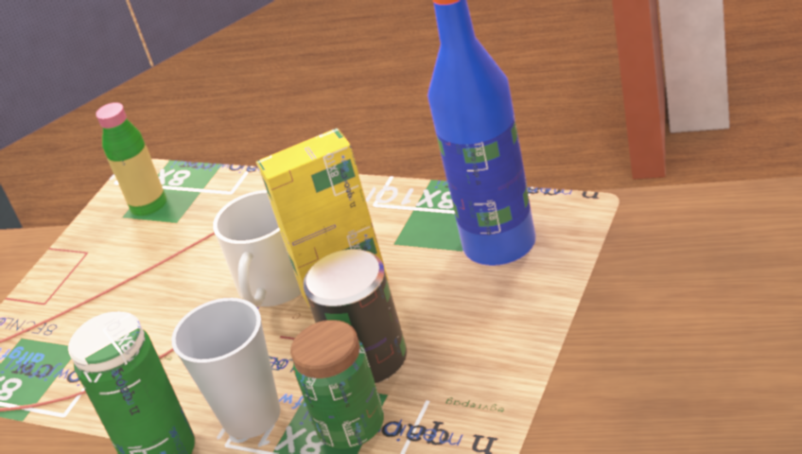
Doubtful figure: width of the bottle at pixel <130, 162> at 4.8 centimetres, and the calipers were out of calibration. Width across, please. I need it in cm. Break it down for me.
Distance ≈ 139.6 cm
Endpoints: (110, 167), (148, 151)
Span in pixels = √((148 − 110)² + (167 − 151)²) = 41 px
Focal length ≈ 1240 px
Actual span = distance × span in pixels / focal length = 139.6 × 41 / 1240 = 4.6 cm
